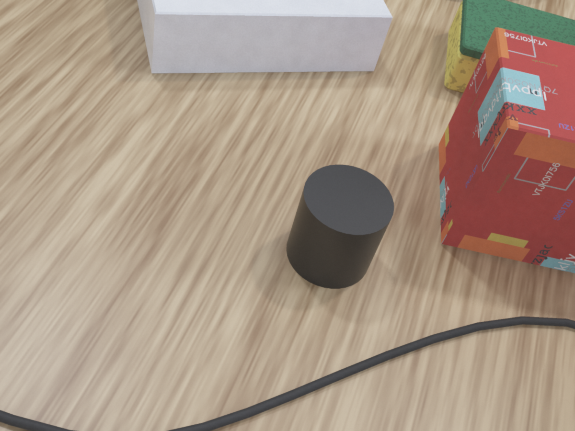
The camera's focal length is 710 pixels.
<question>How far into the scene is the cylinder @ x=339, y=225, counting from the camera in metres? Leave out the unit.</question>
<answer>0.272</answer>
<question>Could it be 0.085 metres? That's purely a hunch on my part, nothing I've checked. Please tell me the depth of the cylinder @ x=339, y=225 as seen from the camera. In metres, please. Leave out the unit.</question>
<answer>0.272</answer>
